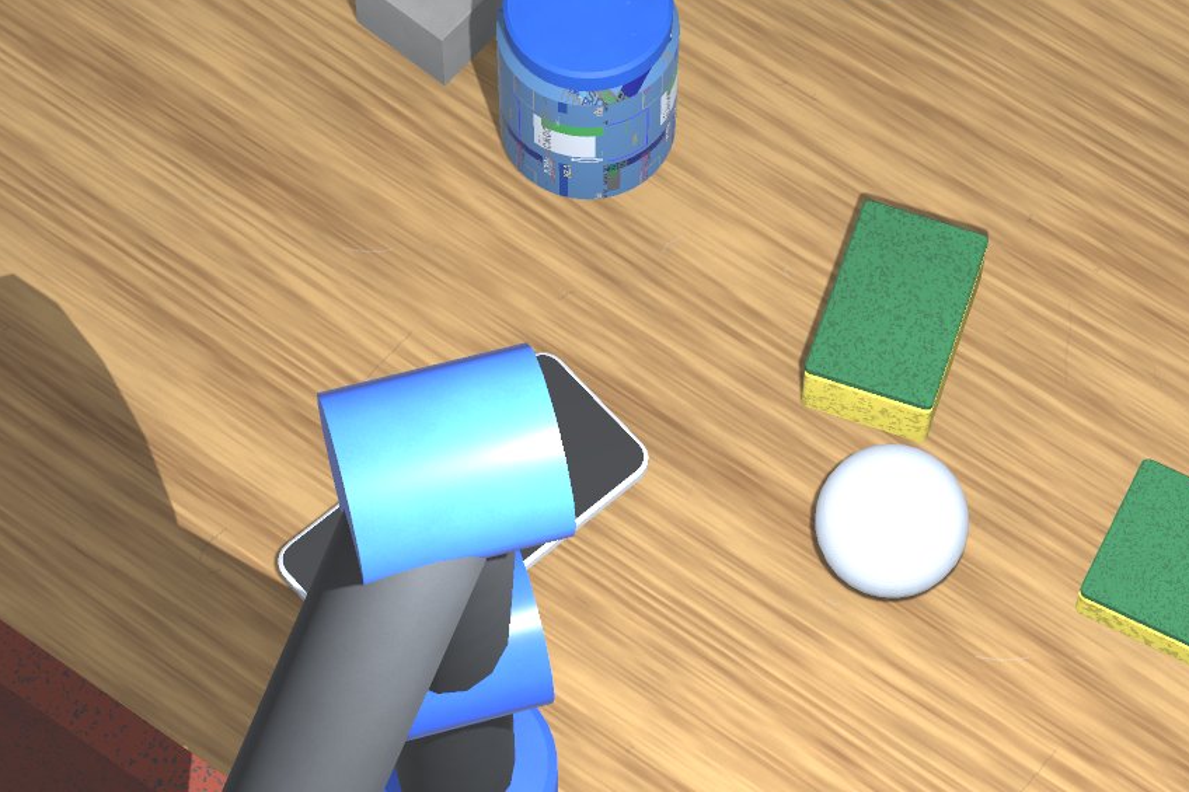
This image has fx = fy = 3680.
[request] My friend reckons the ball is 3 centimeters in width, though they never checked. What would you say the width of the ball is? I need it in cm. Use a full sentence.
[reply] The width of the ball is 6 centimeters.
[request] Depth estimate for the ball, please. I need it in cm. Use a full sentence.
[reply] The distance between the lens and the ball is 156 centimeters.
